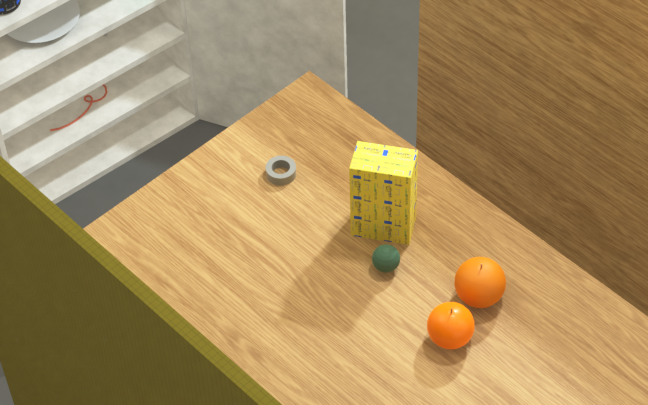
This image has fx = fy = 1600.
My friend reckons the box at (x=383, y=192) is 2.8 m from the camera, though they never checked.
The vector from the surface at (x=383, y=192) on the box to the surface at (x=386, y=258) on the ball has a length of 0.11 m.
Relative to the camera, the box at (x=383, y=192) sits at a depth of 2.58 m.
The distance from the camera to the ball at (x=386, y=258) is 2.59 m.
